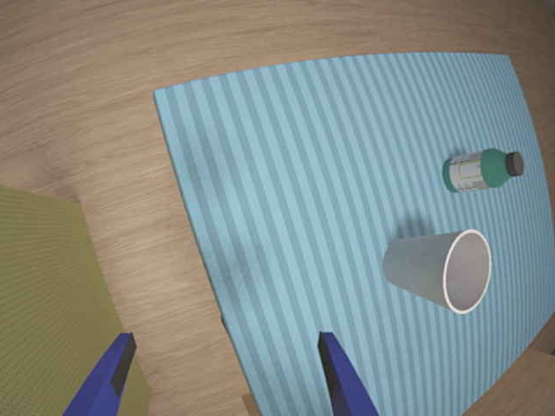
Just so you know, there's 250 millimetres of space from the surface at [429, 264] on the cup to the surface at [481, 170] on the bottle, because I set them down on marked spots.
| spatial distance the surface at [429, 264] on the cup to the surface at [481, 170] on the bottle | 250 millimetres |
